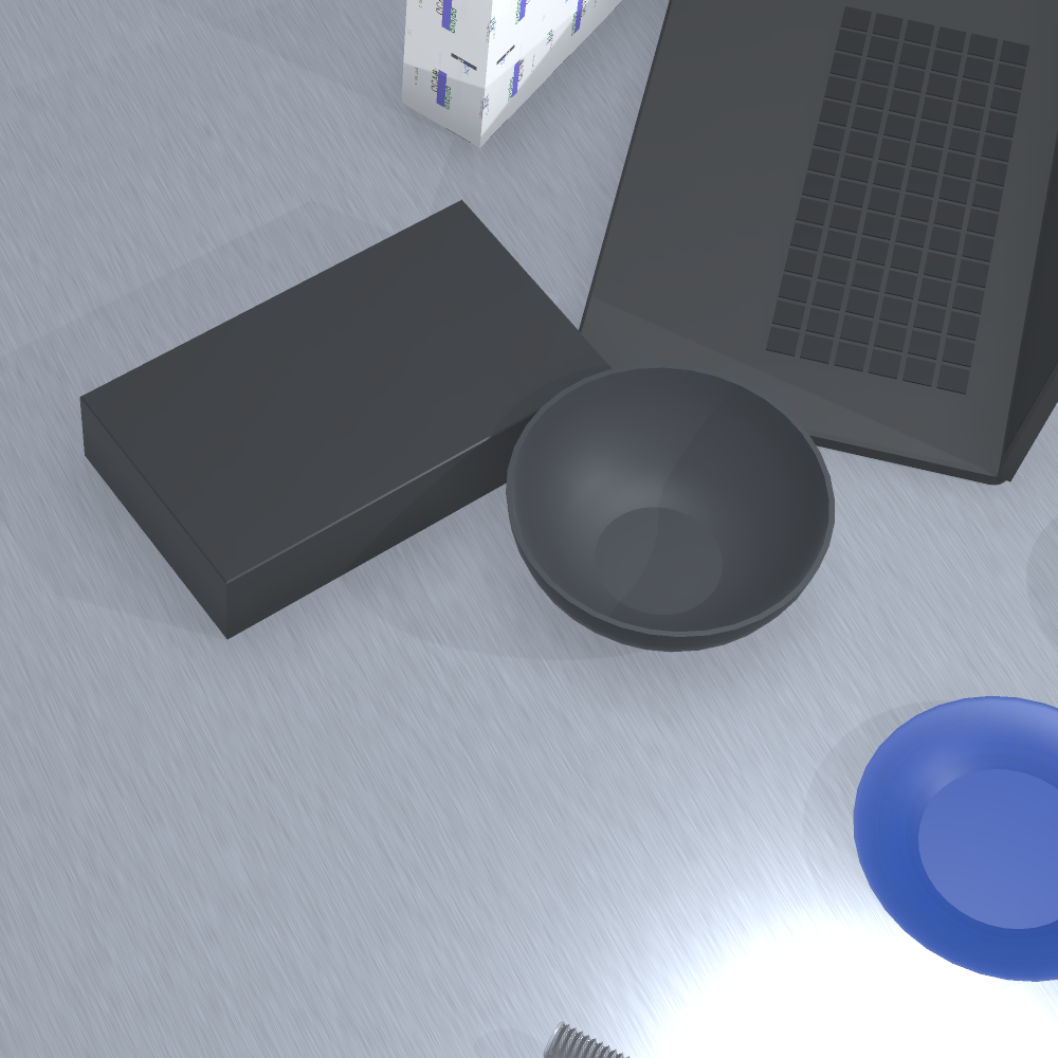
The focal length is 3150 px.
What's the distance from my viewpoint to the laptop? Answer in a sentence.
Along the camera's viewing axis, the laptop is 1.77m out.
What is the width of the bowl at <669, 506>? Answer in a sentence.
The true width of the bowl at <669, 506> is 0.17m.
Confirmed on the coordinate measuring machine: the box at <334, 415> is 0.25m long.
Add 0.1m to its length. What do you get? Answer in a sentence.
Going by the figure you gave, it's 0.35m.
